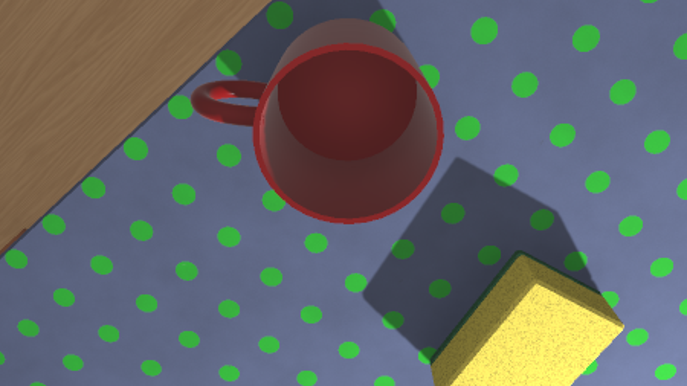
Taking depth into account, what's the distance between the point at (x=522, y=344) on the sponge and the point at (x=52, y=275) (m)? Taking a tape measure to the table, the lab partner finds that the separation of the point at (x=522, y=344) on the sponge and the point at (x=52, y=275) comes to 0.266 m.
It's 0.266 m, as stated.
